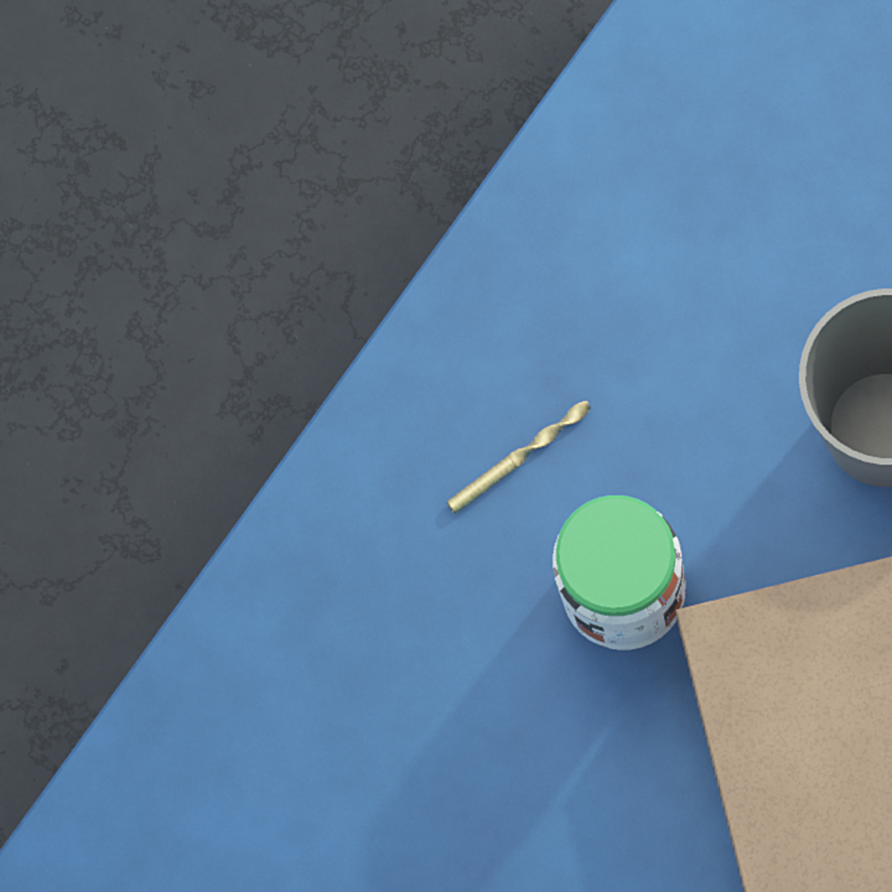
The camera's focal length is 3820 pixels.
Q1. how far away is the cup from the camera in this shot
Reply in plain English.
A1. The cup sits 1.92 metres from the camera.

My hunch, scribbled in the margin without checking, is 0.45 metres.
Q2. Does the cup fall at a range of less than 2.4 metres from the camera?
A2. yes

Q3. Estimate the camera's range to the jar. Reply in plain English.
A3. The range from the camera to the jar is 1.8 metres.

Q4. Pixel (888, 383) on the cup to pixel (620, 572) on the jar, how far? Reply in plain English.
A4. The segment joining pixel (888, 383) on the cup and pixel (620, 572) on the jar has a length of 0.2 metres.

